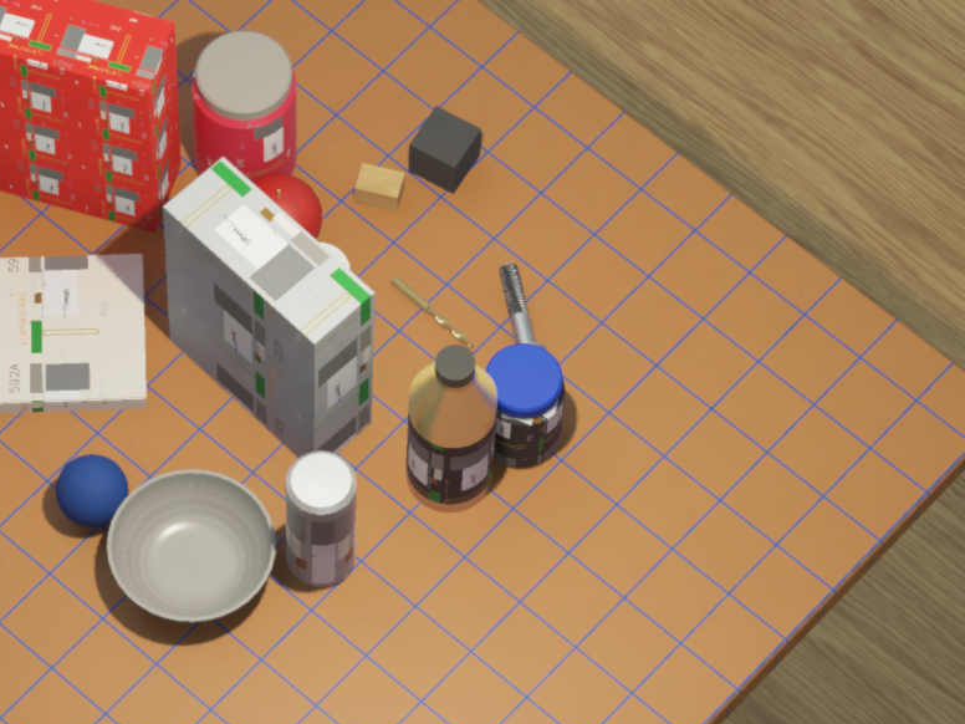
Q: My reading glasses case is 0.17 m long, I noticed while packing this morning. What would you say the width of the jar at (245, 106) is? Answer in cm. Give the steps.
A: Depth ≈ 383.7 cm
Endpoints: (193, 106), (295, 106)
Size in pixels = 295 - 193 = 102 px
Focal length ≈ 4900 px
Actual size = depth × size in pixels / focal length = 383.7 × 102 / 4900 = 8.0 cm
